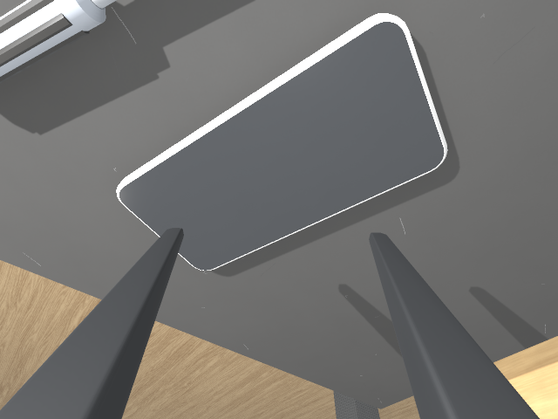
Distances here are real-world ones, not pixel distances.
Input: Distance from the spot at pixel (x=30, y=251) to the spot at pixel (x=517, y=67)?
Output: 276 mm
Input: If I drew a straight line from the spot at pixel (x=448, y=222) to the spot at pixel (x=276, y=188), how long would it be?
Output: 100 mm
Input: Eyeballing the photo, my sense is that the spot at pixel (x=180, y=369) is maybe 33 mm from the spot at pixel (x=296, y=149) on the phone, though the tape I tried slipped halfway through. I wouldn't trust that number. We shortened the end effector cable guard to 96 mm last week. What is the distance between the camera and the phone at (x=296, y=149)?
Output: 142 mm
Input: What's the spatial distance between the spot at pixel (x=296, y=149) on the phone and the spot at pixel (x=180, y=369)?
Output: 2457 mm
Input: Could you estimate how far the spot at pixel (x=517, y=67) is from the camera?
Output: 127 mm
